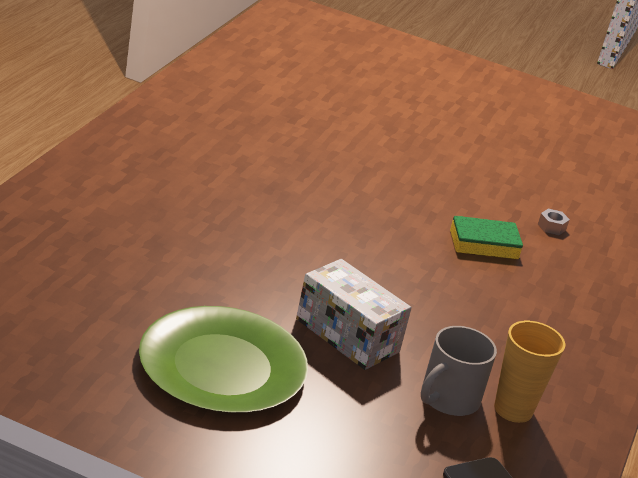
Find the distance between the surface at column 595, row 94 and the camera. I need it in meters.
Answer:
4.64 metres
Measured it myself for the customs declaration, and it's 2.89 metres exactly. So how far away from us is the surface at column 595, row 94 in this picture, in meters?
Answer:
2.89 metres
